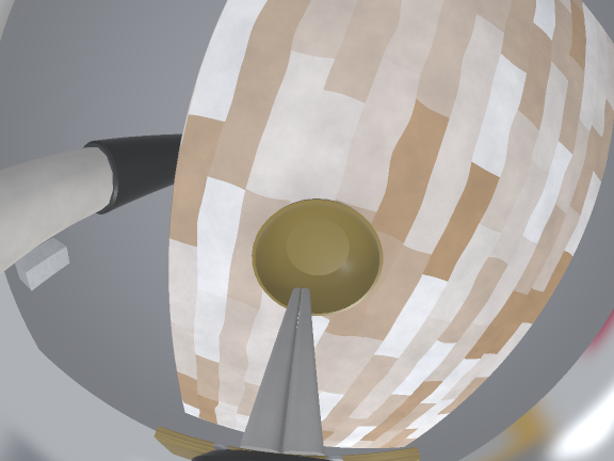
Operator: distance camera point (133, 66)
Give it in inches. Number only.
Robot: 35.5
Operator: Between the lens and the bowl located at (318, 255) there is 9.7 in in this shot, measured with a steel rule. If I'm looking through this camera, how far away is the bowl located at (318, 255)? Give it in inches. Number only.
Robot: 9.7
